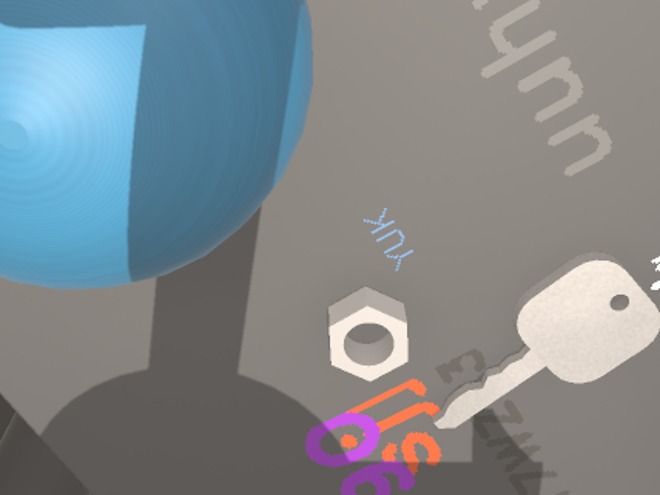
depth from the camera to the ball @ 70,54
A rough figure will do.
0.1m
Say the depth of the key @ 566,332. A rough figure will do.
0.19m
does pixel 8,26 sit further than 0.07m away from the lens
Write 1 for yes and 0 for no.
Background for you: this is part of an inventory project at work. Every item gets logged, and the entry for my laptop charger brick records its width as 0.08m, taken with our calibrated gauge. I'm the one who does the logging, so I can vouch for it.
1
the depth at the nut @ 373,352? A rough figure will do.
0.19m
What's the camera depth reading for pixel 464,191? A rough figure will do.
0.18m
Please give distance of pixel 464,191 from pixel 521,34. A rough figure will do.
0.03m
